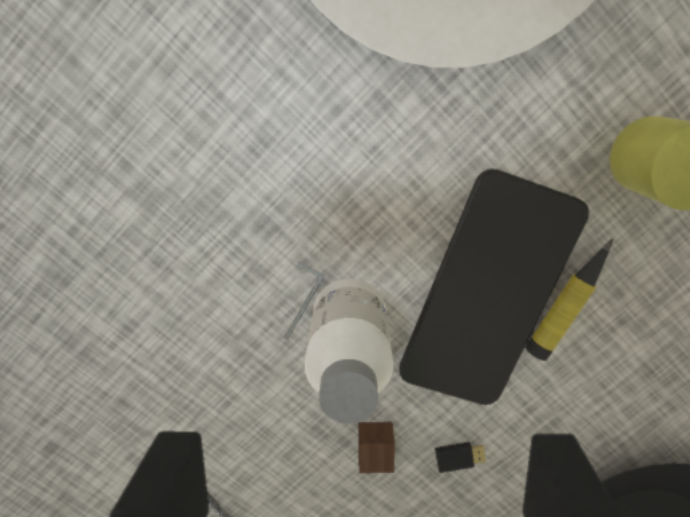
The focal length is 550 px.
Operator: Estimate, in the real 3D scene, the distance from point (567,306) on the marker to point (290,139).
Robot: 206 millimetres
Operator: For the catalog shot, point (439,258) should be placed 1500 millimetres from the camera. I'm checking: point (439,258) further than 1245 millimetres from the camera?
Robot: no
